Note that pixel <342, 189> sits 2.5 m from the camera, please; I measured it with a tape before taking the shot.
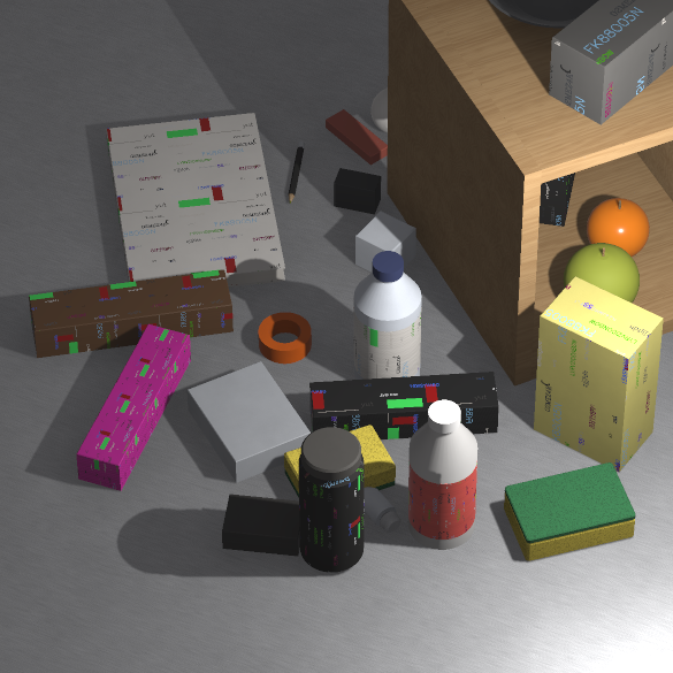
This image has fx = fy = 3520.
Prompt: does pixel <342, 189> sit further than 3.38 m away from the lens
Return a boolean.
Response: false

